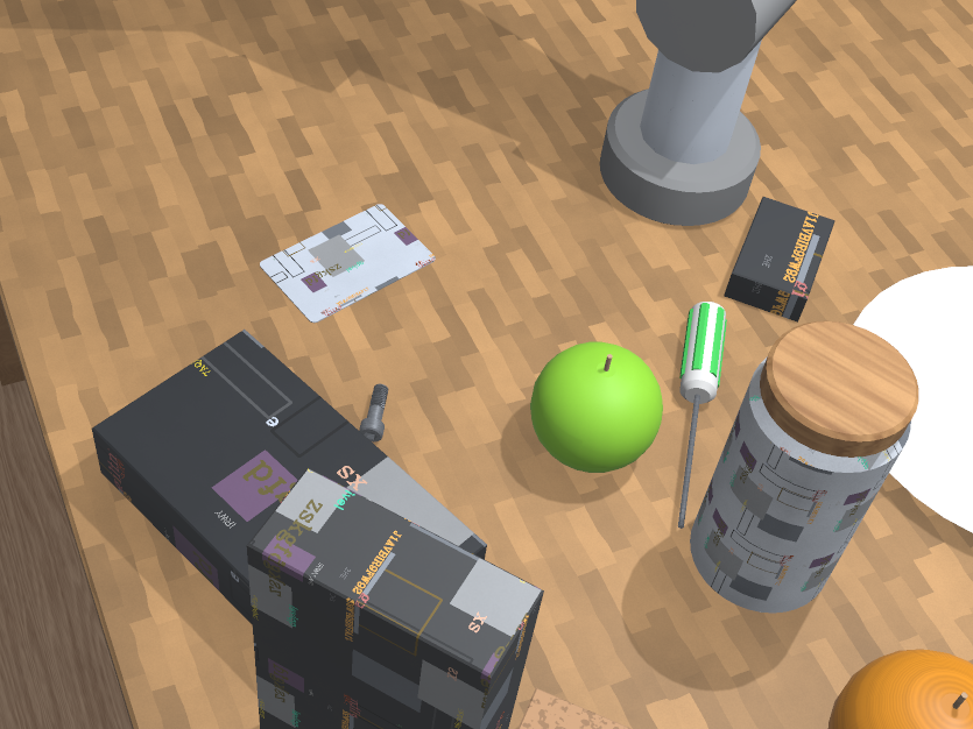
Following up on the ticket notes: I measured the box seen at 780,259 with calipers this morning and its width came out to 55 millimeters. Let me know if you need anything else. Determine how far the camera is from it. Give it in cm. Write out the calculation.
Actual size ~ 5.5 cm (given)
Endpoints: (743, 245), (816, 271)
Size in pixels = sqrt((816 - 743)**2 + (271 - 245)**2) = 77 px
Focal length ~ 1410 px
Distance from the camera = focal length * actual size / size in pixels = 1410 * 5.5 / 77 = 100.7 cm
